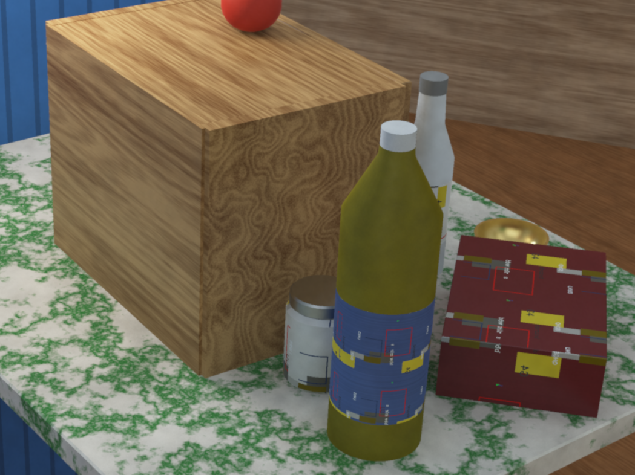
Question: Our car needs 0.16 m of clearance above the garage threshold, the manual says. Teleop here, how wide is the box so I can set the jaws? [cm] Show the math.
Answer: Distance from the camera ≈ 139.8 cm
Endpoints: (446, 313), (606, 335)
Apparent span = √((606 - 446)² + (335 - 313)²) = 162 px
Focal length ≈ 1440 px
True span = distance from the camera · apparent span / focal length = 139.8 · 162 / 1440 = 15.7 cm
